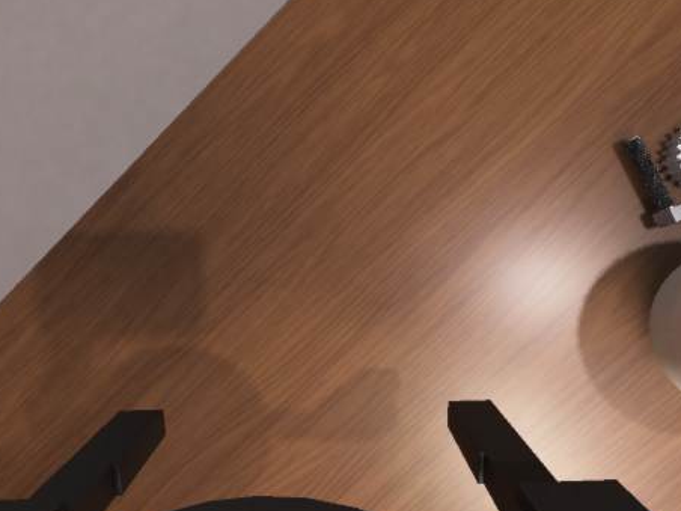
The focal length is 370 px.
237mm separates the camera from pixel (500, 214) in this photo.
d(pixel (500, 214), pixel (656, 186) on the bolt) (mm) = 83
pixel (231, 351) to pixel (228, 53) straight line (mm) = 1560
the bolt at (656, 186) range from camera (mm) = 216
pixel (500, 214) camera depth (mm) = 237
